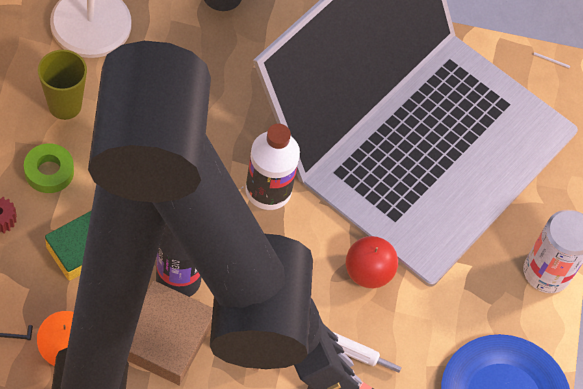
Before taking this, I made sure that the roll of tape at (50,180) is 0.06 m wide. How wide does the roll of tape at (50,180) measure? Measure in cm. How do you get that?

Actual span = 6.0 cm (given)
Answer: 6.0 cm
